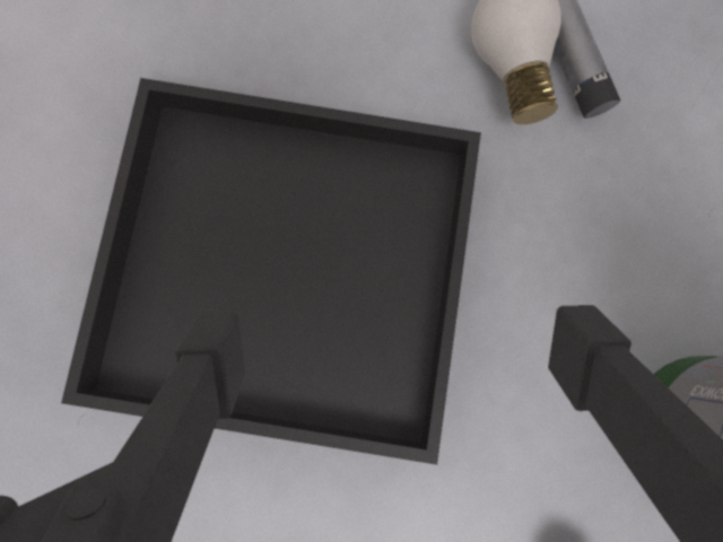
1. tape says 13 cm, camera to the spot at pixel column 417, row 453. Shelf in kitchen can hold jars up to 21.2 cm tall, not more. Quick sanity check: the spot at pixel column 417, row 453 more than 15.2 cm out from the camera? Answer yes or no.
no
